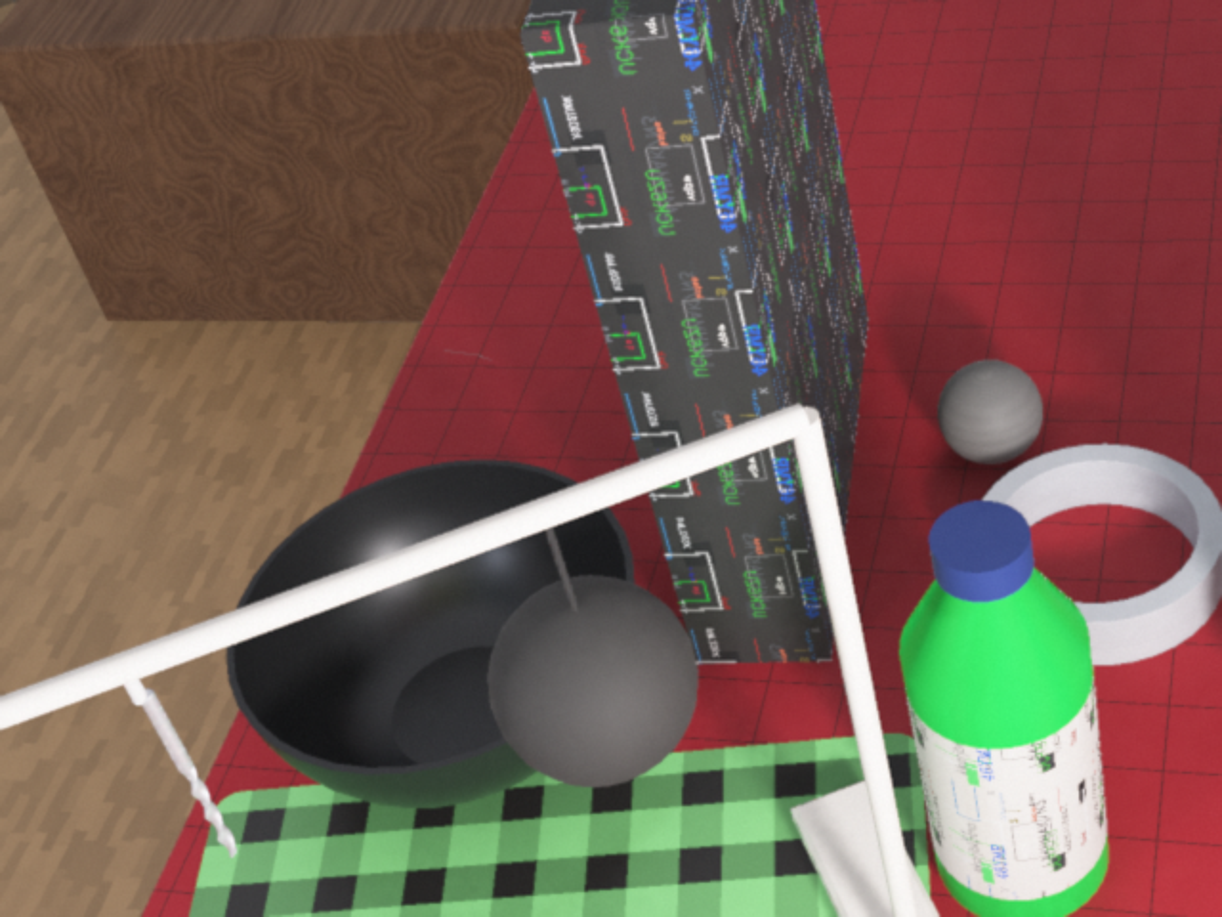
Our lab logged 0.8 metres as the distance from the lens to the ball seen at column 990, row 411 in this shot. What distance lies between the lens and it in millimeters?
800 millimeters

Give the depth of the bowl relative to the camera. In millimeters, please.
around 814 millimeters

